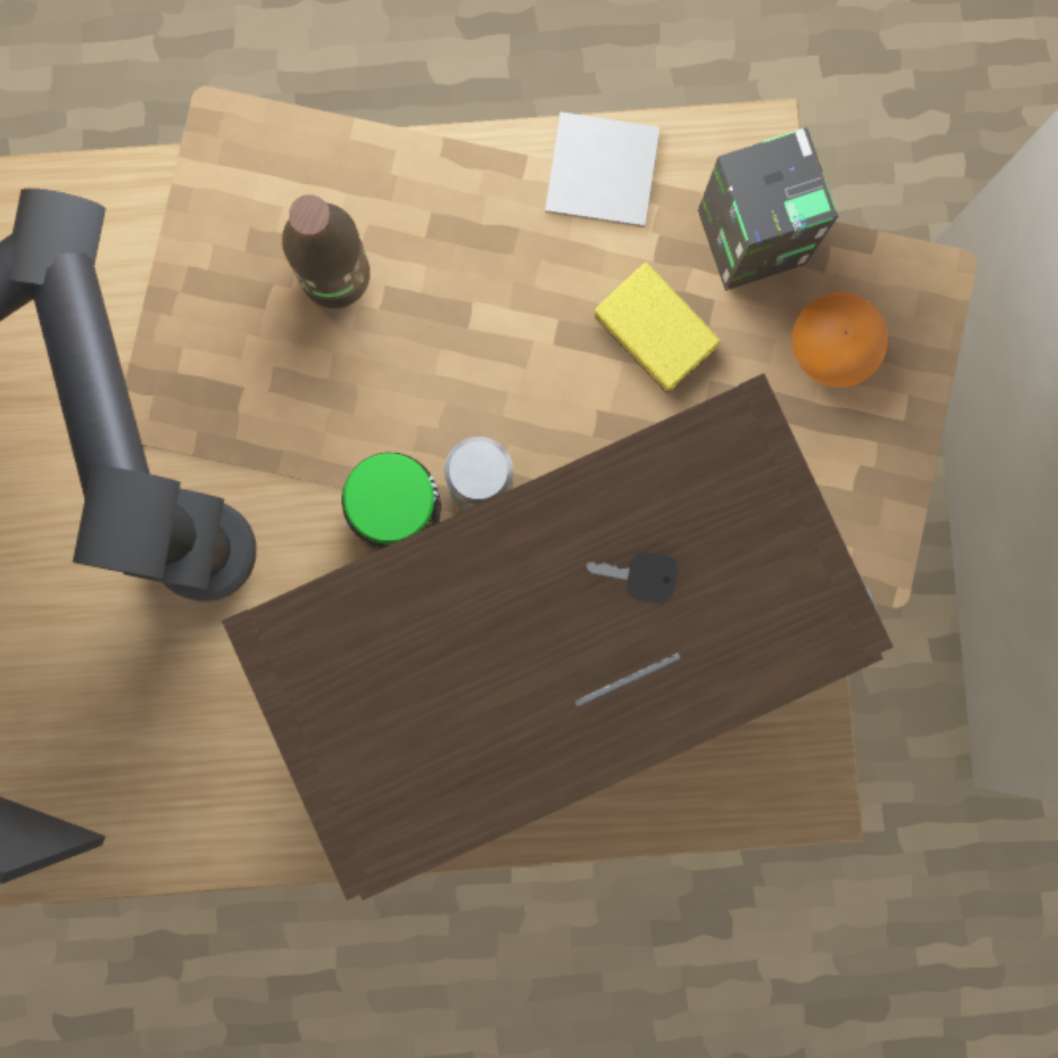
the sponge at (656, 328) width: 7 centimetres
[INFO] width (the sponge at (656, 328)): 7 centimetres
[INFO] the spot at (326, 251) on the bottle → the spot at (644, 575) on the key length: 69 centimetres
